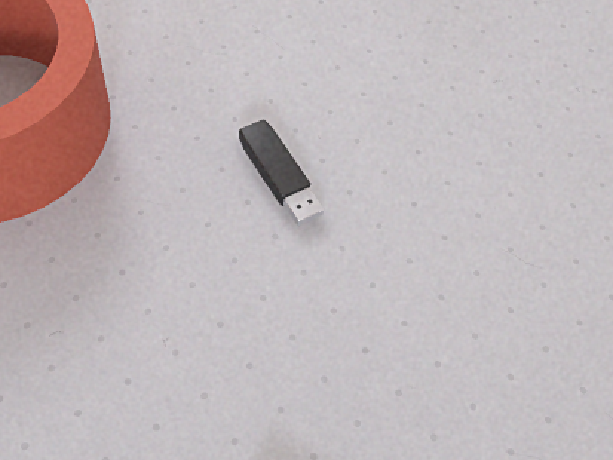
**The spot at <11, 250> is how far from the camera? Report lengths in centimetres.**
Maybe 27 cm.

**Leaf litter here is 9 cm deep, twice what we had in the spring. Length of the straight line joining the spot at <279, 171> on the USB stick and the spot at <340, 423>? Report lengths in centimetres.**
Straight line: 10 cm.

